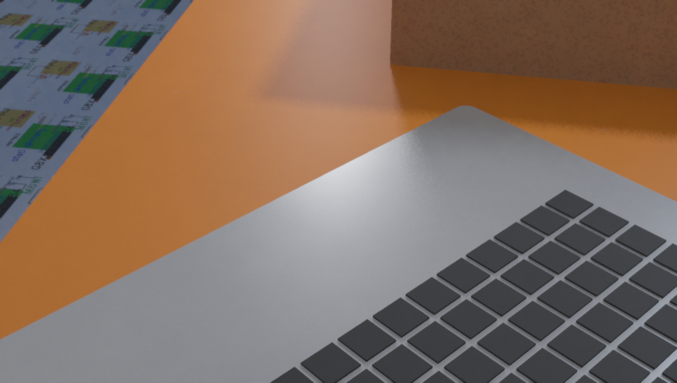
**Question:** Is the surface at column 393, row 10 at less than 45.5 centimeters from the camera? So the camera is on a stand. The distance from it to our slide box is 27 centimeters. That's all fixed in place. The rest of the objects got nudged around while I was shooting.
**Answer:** no

